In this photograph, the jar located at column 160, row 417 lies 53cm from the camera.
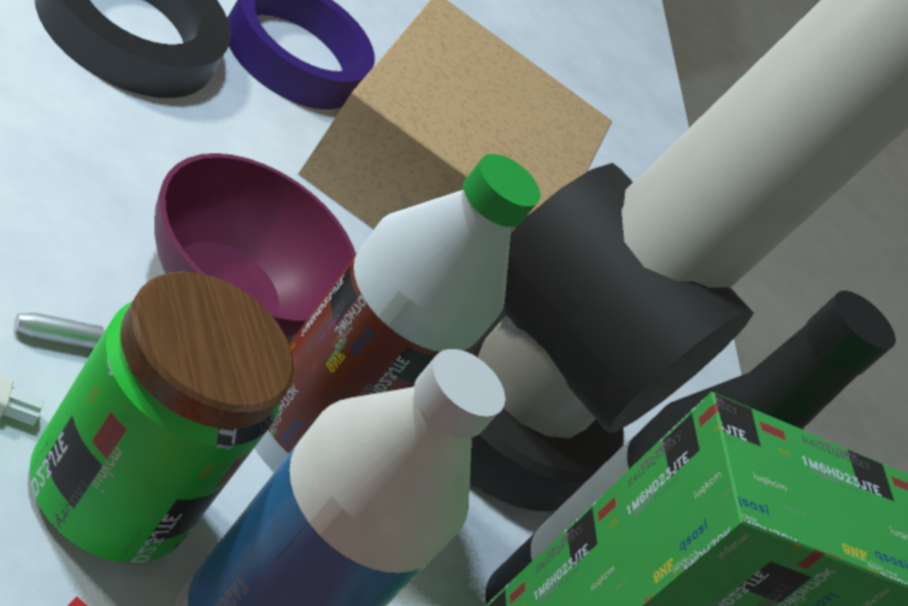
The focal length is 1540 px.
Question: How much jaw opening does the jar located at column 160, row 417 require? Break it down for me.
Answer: Depth = 53.0 cm (your figure)
Edge pixels: (82, 369), (239, 467)
Apparent size = √((239 - 82)² + (467 - 369)²) = 185 px
True size = depth × apparent size / focal length = 53.0 × 185 / 1540 = 6.4 cm
